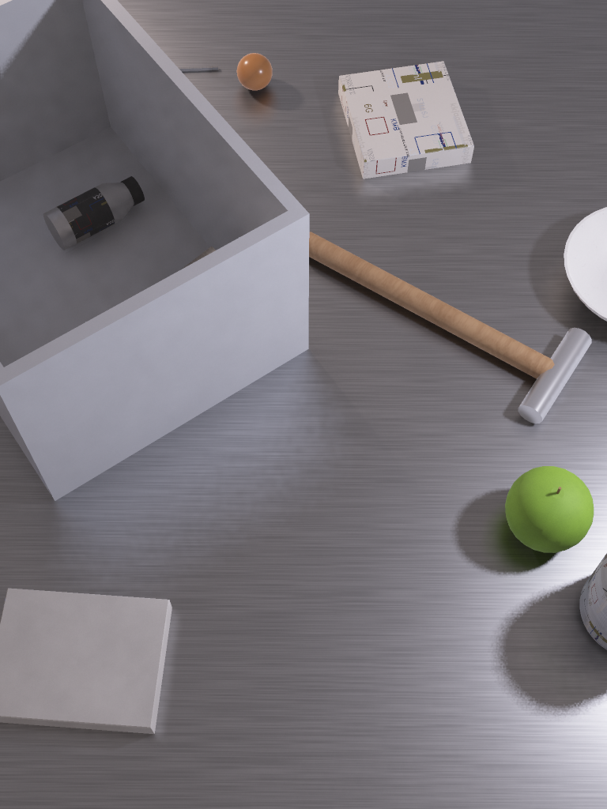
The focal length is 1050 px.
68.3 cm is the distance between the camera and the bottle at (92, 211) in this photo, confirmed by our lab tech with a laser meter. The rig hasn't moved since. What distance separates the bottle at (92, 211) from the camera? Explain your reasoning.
Distance = 68.3 cm (given)
So the depth is 68.3 cm.
